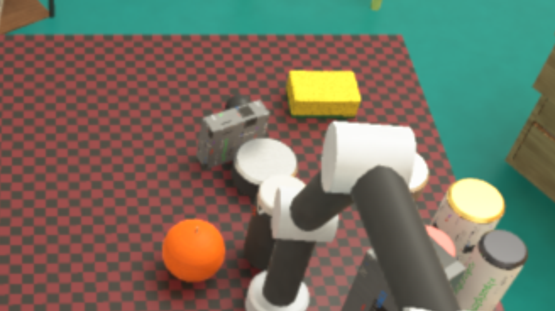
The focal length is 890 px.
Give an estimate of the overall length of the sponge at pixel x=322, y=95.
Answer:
It's 9.9 centimetres long.
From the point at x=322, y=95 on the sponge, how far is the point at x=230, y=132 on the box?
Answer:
I get 17.1 centimetres.
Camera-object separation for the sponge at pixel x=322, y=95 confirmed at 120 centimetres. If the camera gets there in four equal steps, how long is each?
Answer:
It works out to 30 centimetres.
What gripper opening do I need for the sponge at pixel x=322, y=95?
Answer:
6.5 centimetres
